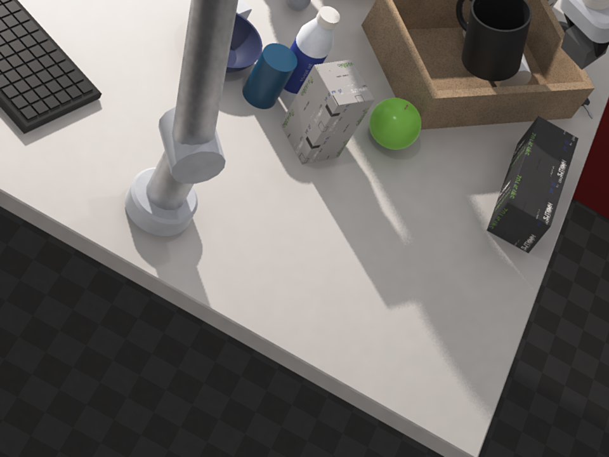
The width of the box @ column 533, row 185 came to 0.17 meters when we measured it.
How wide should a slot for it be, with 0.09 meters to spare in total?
0.26 meters

